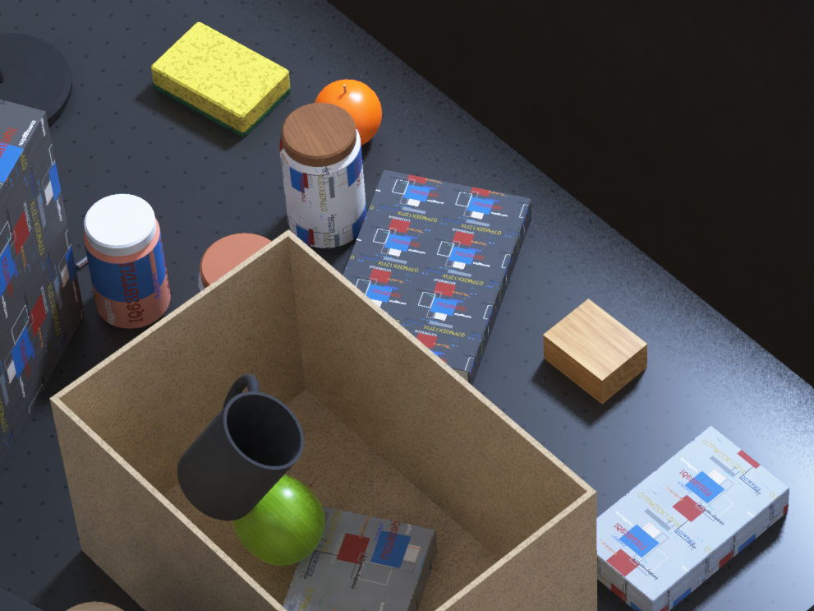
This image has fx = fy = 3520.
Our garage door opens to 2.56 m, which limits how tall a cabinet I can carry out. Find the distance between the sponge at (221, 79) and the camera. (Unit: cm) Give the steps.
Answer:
Physical size ≈ 7.9 cm
Edge pixels: (201, 113), (240, 44)
Size in the image = √((240 - 201)² + (113 - 44)²) = 79 px
Depth = focal length · physical size / size in the image = 3520 · 7.9 / 79 = 352.0 cm
